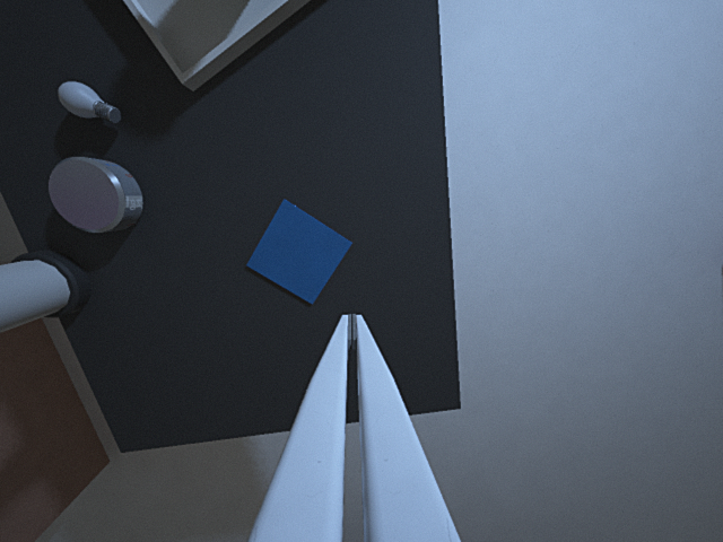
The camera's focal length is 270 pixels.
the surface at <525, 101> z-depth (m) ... 0.93
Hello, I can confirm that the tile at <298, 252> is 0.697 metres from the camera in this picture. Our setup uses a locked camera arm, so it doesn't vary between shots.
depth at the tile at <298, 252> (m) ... 0.697
